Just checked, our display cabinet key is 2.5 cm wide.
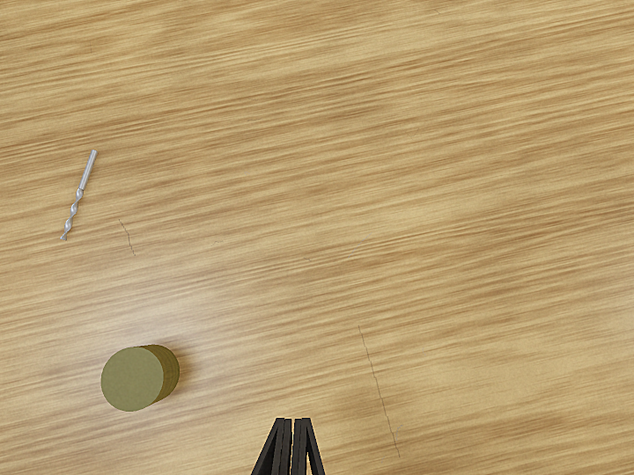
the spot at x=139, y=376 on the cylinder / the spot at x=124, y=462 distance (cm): 5.2
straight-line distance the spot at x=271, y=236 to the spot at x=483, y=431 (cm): 14.5
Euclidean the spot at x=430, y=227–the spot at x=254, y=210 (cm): 9.5
